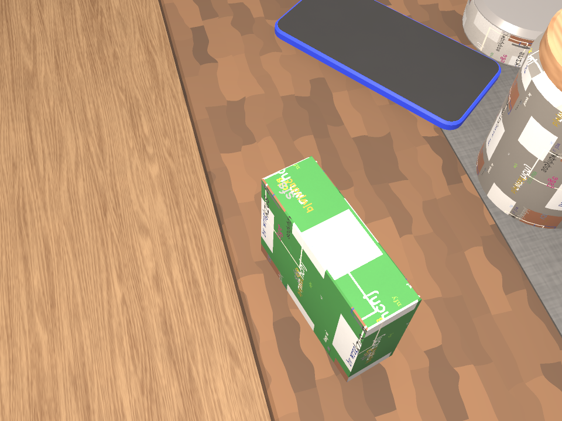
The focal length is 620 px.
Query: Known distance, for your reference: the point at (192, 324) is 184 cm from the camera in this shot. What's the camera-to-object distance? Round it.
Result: According to the information above, 184 cm.
